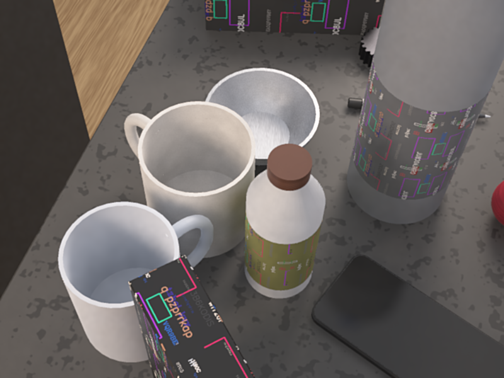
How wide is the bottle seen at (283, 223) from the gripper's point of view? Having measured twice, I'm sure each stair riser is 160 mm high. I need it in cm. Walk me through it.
Depth ~ 54.2 cm
Endpoints: (246, 219), (321, 222)
Span in the image = sqrt((321 - 246)**2 + (222 - 219)**2) = 75 px
Focal length ~ 760 px
Physical span = depth * span in the image / focal length = 54.2 * 75 / 760 = 5.3 cm
